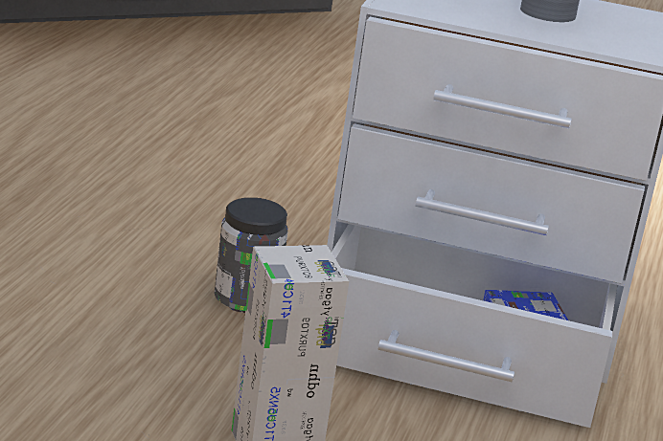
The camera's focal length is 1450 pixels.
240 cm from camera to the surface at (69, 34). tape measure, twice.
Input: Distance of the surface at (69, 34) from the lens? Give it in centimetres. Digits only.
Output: 240
